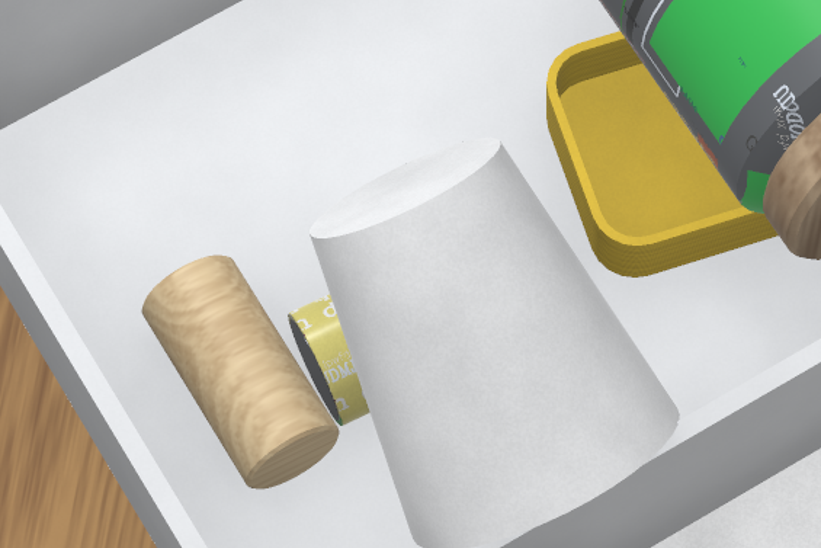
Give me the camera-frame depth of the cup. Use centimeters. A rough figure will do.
Close to 84cm.
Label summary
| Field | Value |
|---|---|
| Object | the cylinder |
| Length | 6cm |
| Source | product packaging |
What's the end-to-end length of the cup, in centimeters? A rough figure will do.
9cm end to end.
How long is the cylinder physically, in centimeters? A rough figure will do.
The stated value is 6cm.
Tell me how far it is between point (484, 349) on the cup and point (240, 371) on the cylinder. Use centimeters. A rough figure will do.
It comes to 10cm.
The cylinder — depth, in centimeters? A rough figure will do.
The depth is 88cm.
